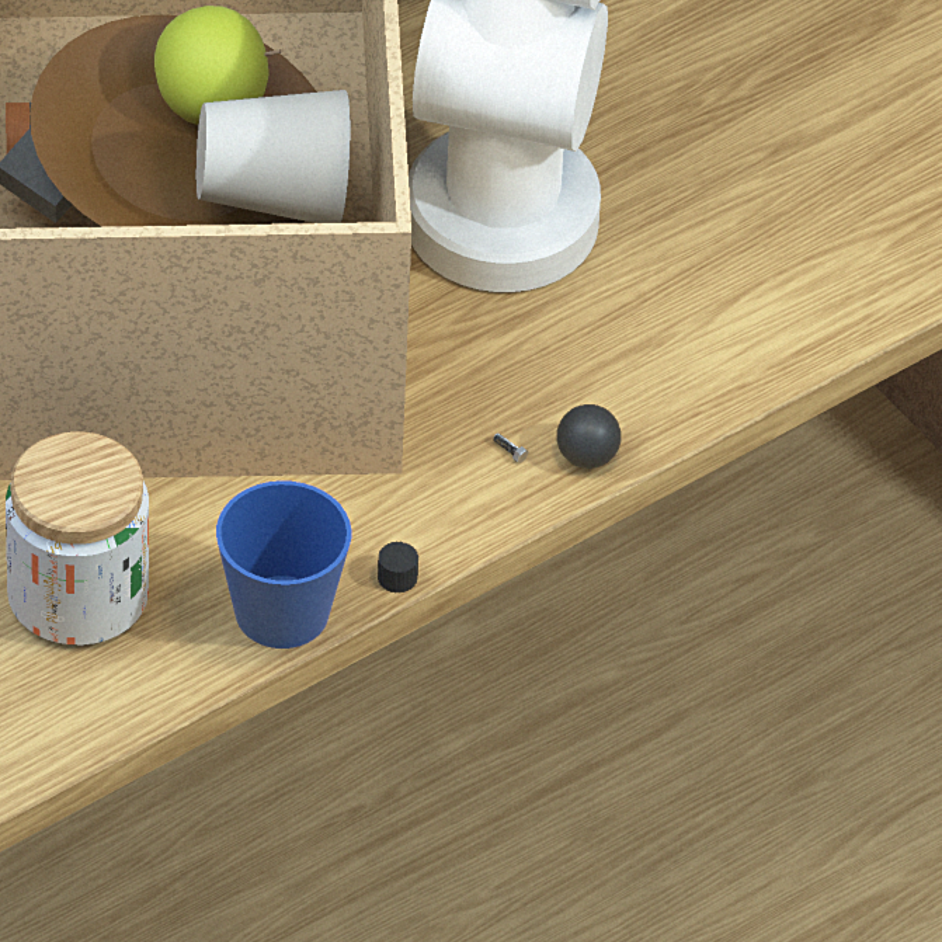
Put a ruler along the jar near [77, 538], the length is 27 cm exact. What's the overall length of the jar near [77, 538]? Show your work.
Real size ~ 27.0 cm (given)
There's nothing to calculate: the length is 27.0 cm.
